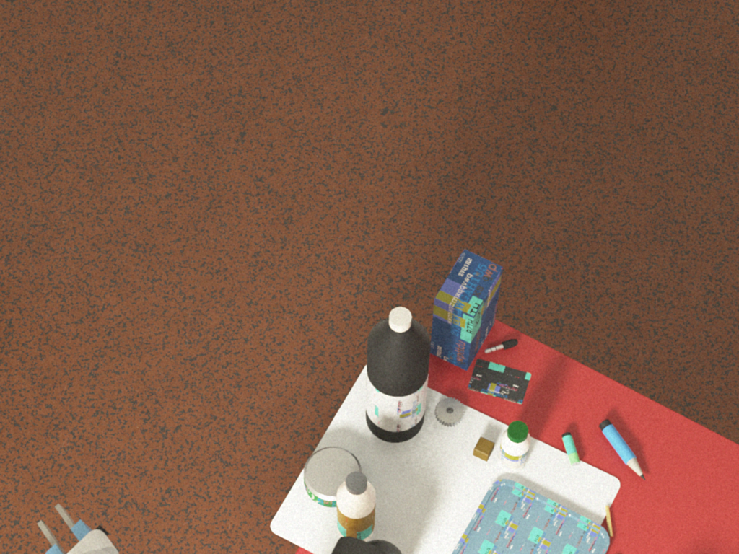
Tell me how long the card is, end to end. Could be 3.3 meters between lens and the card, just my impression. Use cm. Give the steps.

Depth ≈ 271.4 cm
Edges: (472, 373), (526, 389)
Apparent span = √((526 − 472)² + (389 − 373)²) = 56 px
Focal length ≈ 1790 px
Physical span = depth × apparent span / focal length = 271.4 × 56 / 1790 = 8.5 cm
